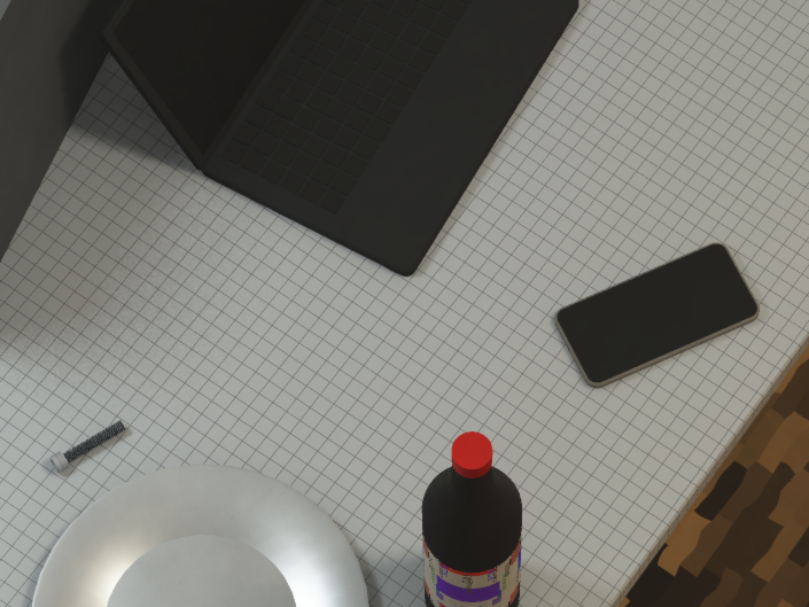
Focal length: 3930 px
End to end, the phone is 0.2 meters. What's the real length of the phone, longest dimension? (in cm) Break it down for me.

Physical span = 20.0 cm, as given
So the length is 20.0 cm.
